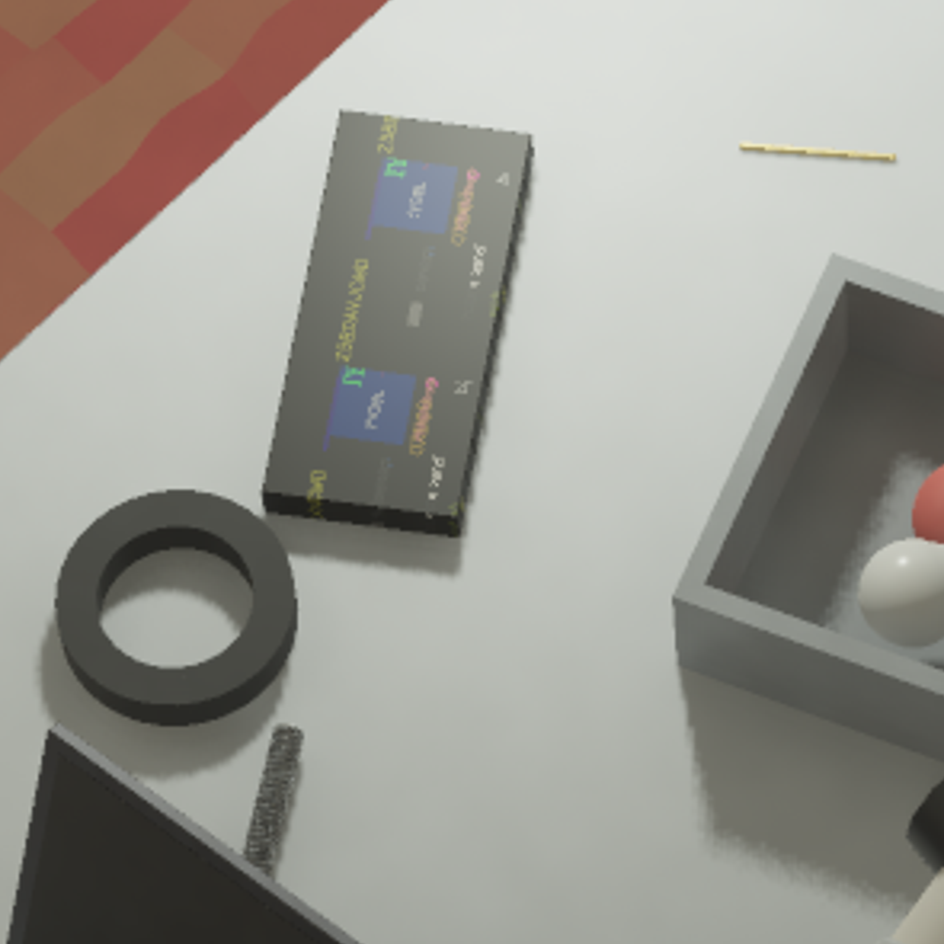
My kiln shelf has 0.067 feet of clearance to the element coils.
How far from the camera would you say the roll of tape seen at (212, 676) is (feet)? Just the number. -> 13.7
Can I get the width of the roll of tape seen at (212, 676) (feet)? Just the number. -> 0.4
